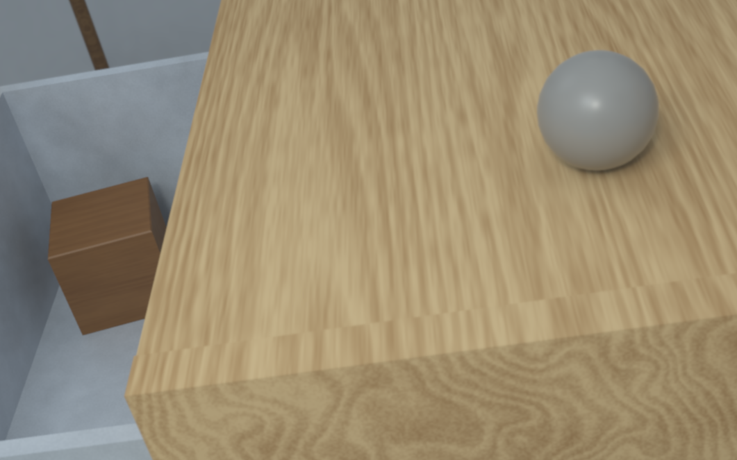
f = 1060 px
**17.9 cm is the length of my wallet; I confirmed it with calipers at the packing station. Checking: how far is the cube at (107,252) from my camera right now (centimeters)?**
57.3

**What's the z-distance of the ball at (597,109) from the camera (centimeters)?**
33.5

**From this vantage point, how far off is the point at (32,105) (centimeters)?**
60.9

